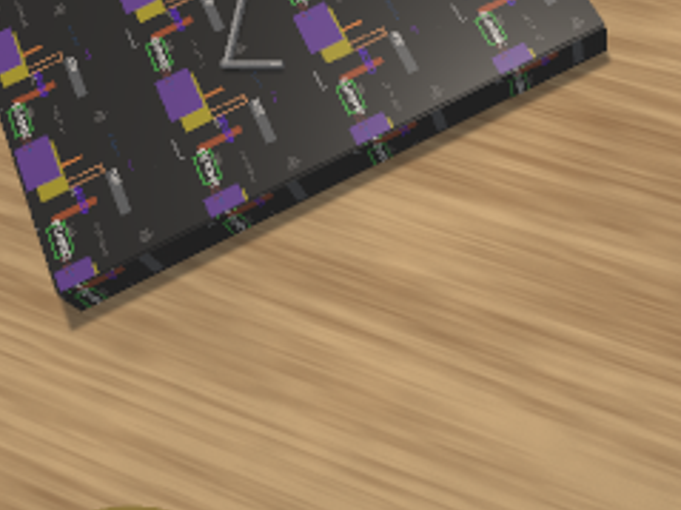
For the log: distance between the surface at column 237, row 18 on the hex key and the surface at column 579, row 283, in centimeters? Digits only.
18.7

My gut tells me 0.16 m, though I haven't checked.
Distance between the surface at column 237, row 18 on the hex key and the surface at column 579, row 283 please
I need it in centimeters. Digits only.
18.7

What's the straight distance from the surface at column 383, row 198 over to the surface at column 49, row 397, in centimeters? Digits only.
15.1

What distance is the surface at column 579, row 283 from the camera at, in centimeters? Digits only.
36.1

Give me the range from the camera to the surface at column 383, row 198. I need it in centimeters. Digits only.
40.1

